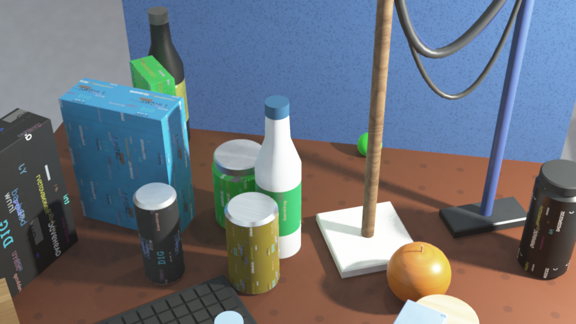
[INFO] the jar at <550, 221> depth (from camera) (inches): 36.1
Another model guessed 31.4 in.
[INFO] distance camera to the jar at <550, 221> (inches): 36.1
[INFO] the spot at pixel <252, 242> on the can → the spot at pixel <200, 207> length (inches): 8.7
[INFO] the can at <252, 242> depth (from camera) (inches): 35.4
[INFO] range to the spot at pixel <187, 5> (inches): 59.1
